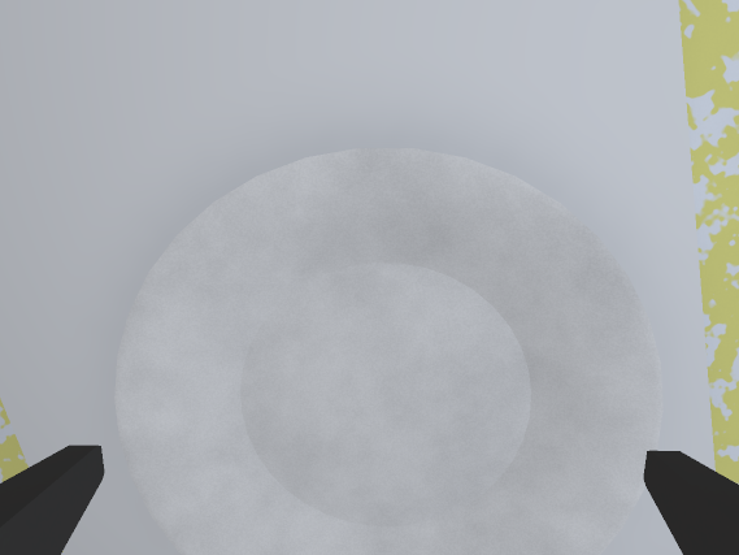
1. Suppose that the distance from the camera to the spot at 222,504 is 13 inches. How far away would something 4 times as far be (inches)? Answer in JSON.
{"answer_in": 52}
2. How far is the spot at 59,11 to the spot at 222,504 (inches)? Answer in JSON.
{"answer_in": 10.3}
